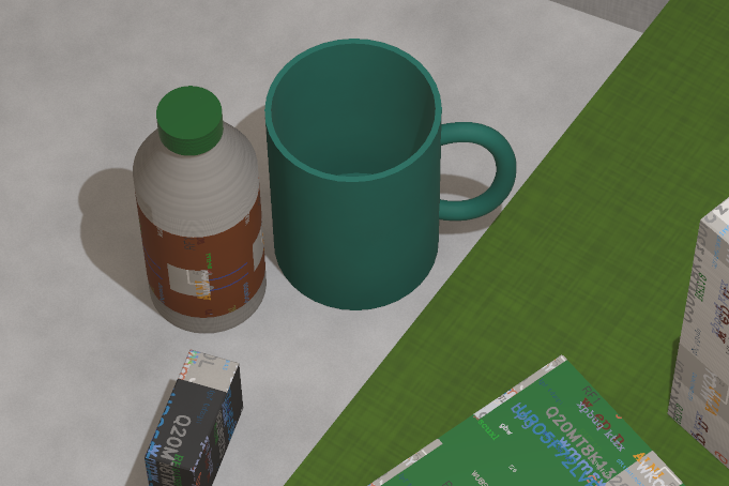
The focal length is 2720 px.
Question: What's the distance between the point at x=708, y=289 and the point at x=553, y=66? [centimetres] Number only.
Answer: 25.6

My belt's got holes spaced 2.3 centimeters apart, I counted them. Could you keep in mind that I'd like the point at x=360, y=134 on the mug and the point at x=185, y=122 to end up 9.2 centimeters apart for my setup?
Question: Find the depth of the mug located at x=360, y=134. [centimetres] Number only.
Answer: 136

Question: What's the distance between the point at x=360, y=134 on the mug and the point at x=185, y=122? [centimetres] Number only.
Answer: 14.9

